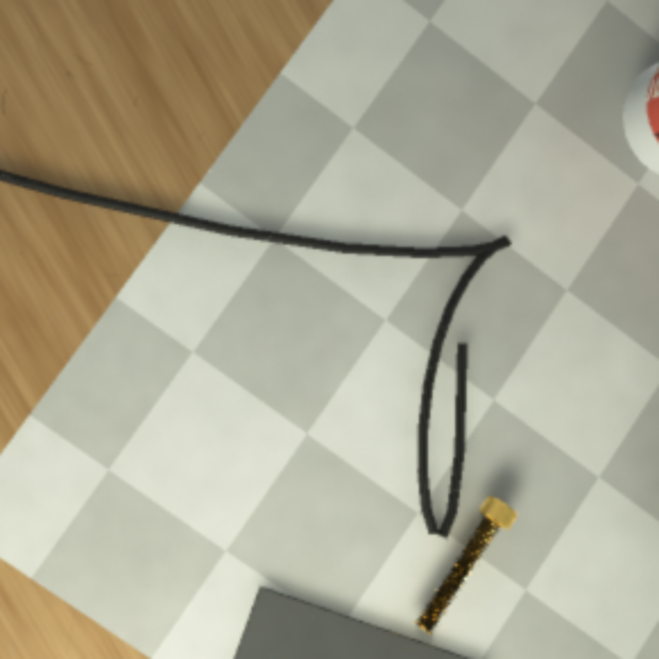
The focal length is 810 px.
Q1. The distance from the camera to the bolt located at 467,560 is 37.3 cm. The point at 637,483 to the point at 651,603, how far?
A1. 5.8 cm

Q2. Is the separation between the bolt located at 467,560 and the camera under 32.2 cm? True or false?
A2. false

